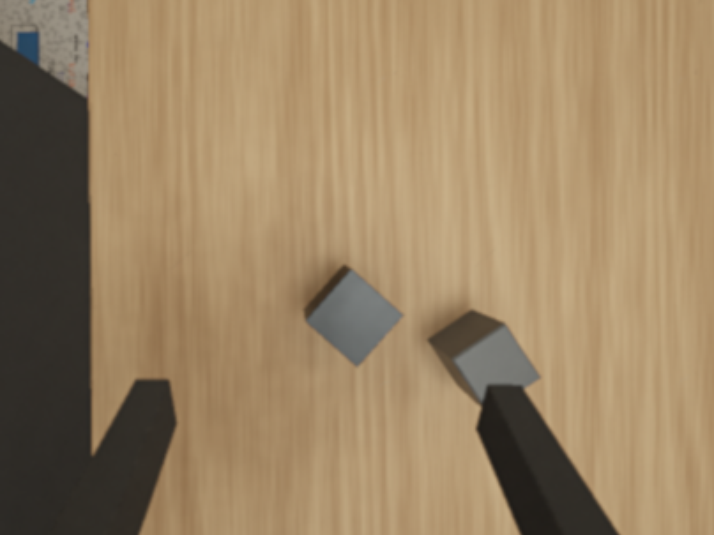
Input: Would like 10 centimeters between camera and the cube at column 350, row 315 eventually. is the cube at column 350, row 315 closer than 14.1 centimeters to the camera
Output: No.
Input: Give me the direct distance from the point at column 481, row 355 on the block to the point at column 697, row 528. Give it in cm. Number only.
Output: 18.4
